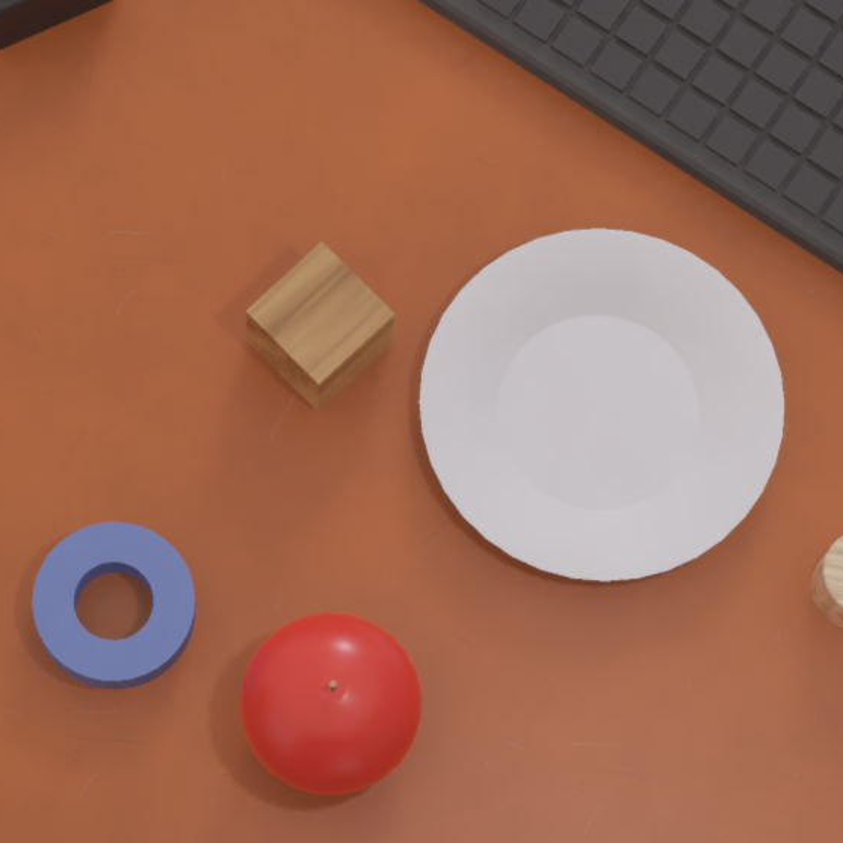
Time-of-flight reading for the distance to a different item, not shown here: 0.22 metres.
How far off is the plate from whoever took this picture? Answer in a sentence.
The depth is 1.33 metres.
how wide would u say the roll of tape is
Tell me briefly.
0.06 metres, roughly.
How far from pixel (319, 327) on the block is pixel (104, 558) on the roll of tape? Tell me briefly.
Somewhere around 0.13 metres.
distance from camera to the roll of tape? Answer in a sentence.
I'd say 1.3 metres.
